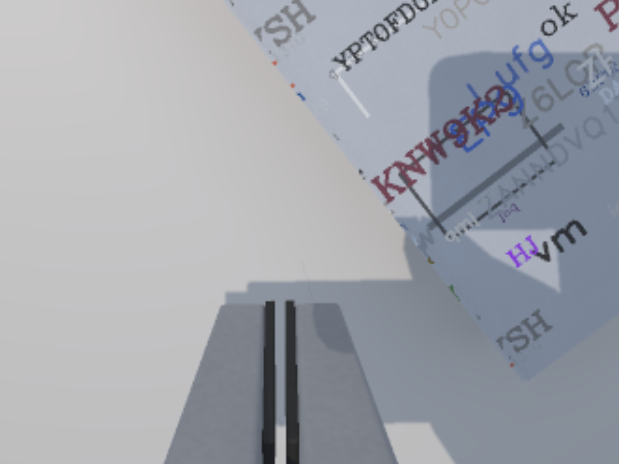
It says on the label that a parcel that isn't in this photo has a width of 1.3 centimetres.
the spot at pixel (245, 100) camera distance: 21.8 centimetres
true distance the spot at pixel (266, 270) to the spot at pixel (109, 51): 7.3 centimetres
